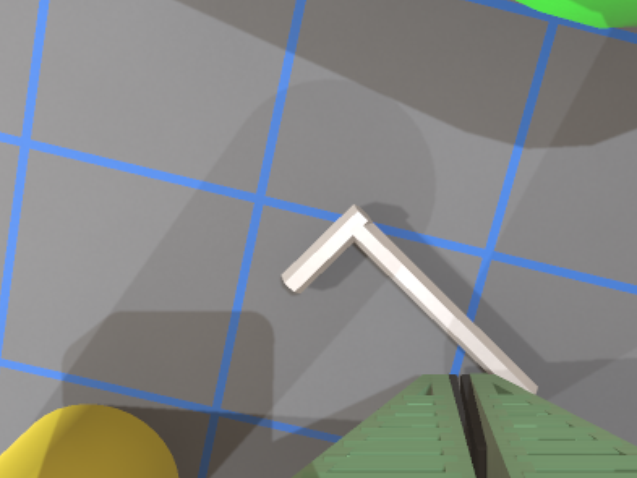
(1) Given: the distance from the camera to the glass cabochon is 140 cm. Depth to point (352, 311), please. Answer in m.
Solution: Approximately 0.131 meters
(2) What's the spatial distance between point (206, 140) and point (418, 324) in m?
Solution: Approximately 0.049 meters
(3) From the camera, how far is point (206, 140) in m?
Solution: Approximately 0.127 meters
